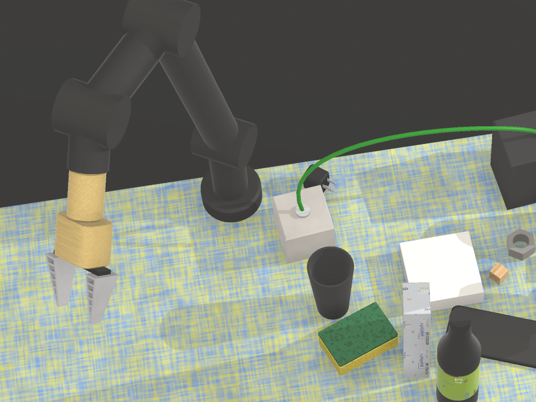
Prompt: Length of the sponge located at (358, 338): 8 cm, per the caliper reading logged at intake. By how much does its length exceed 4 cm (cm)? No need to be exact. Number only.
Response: 4

